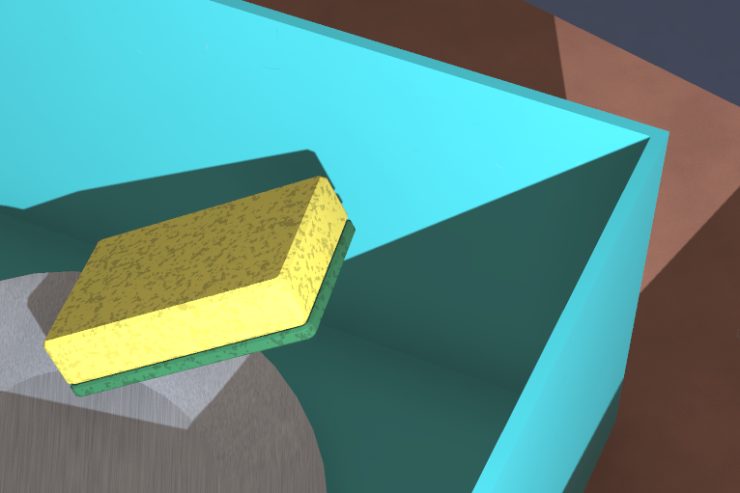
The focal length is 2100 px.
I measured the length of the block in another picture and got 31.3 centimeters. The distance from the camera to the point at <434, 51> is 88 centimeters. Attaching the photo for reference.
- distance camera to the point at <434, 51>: 88 centimeters
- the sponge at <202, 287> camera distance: 65.5 centimeters
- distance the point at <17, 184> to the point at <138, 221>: 5.1 centimeters
